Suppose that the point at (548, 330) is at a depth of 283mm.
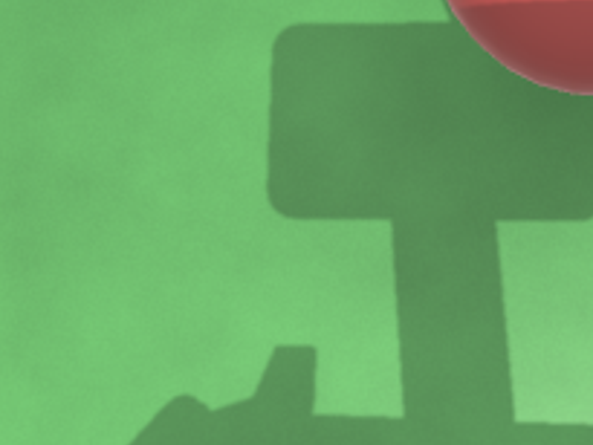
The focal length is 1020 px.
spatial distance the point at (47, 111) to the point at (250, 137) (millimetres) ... 69
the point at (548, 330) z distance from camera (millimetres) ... 283
